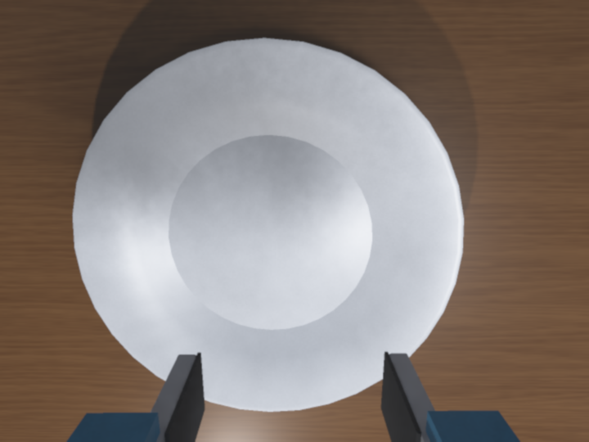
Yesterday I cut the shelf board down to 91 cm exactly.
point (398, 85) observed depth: 20 cm
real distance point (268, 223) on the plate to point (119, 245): 8 cm
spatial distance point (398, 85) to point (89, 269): 19 cm
